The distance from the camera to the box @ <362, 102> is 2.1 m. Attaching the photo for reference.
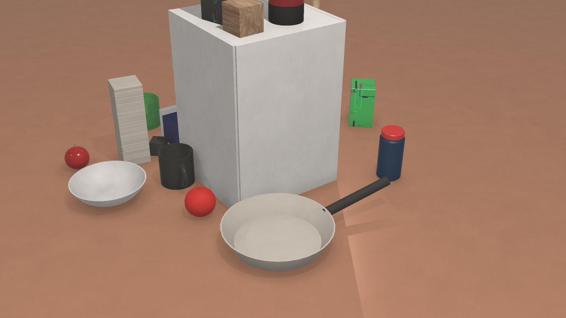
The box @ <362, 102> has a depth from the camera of 2.1 m.
